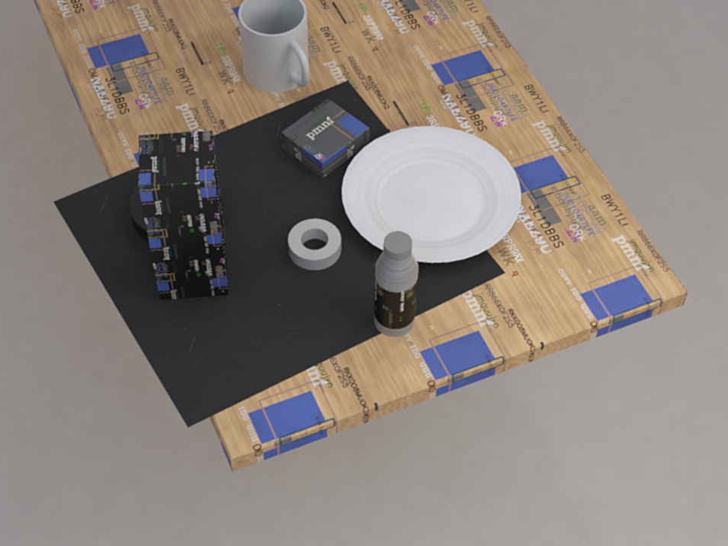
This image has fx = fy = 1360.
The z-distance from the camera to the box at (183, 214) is 1.42 meters.
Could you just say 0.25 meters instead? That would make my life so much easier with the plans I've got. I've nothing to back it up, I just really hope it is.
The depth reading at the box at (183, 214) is 1.42 meters.
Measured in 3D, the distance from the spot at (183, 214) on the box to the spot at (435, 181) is 0.36 meters.
